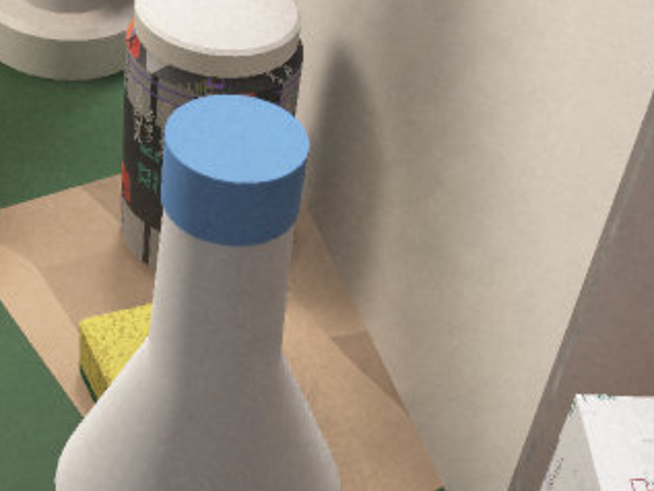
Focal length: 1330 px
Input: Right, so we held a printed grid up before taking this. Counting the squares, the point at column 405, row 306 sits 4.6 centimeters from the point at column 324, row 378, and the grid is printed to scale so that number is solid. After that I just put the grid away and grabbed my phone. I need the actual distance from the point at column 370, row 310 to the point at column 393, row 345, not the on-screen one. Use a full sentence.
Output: As the crow flies, the point at column 370, row 310 to the point at column 393, row 345 is 2.4 centimeters.
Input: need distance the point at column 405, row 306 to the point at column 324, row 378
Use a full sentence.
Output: The straight-line distance between the point at column 405, row 306 and the point at column 324, row 378 is 4.6 centimeters.
